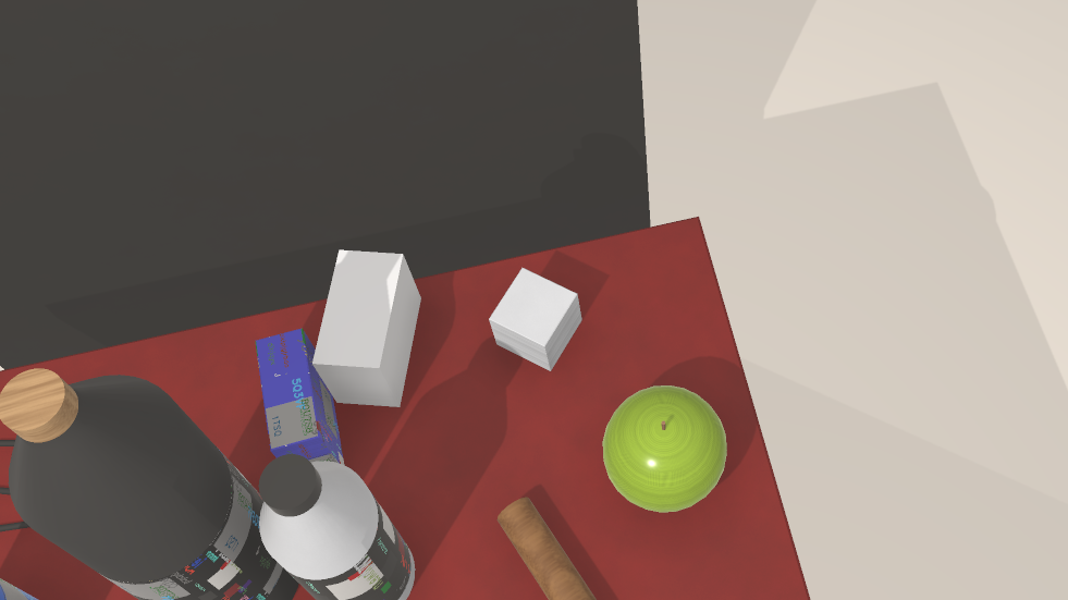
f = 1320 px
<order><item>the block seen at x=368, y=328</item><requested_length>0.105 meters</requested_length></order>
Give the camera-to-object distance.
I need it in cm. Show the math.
Physical span ≈ 10.6 cm
Opposite edges: (352, 403), (382, 253)
Apparent span = √((382 − 352)² + (403 − 253)²) = 153 px
Depth = focal length × physical span ÷ apparent span = 1320 × 10.6 ÷ 153 = 91.5 cm
